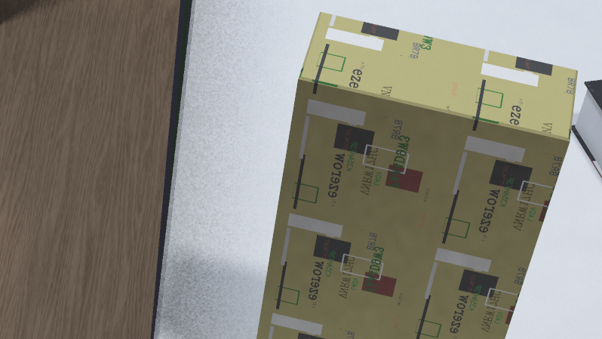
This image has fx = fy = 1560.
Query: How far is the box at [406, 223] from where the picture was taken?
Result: 22.4 inches or so.
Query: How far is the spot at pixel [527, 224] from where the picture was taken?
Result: 21.9 inches from the camera.
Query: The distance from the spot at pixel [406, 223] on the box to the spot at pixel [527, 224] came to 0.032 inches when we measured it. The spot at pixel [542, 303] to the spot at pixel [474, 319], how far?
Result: Roughly 4.8 inches.
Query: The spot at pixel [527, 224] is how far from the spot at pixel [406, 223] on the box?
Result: 0.032 inches can't be right. It looks like about 1.7 inches.
